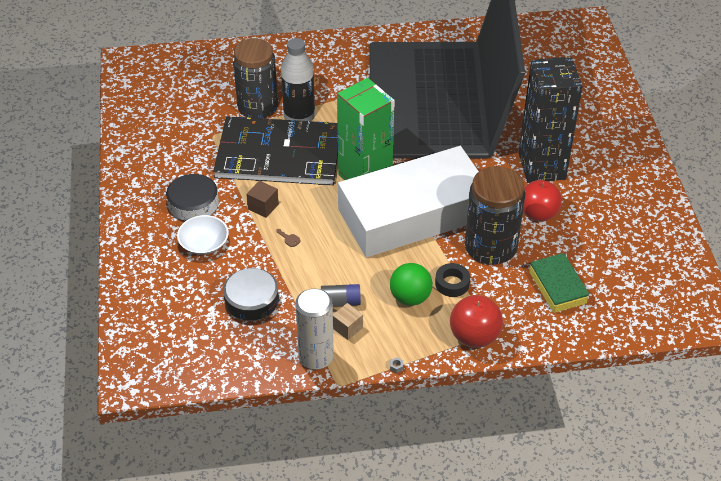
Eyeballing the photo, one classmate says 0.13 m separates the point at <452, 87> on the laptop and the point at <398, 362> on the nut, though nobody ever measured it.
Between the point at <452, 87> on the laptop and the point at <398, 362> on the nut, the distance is 0.63 m.
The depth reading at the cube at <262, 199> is 2.03 m.
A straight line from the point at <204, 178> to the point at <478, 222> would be 0.48 m long.
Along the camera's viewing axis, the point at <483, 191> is 1.89 m out.
